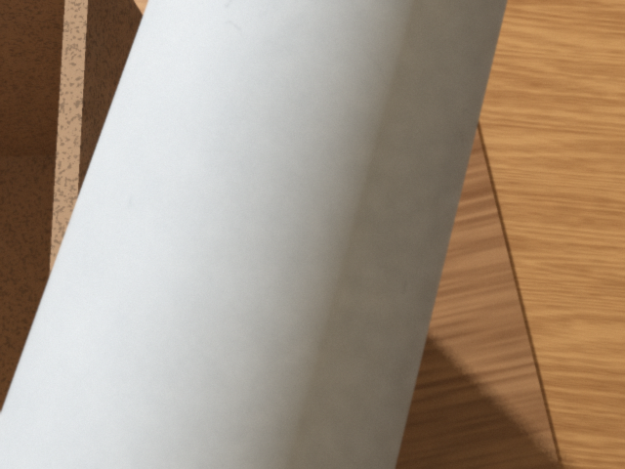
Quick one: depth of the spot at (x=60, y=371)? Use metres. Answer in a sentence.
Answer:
Seen from the camera, the spot at (x=60, y=371) lies at a depth of 0.22 m.
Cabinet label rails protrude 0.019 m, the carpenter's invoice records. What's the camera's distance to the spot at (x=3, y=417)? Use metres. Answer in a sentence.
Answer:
The scene depth at the spot at (x=3, y=417) is 0.23 m.
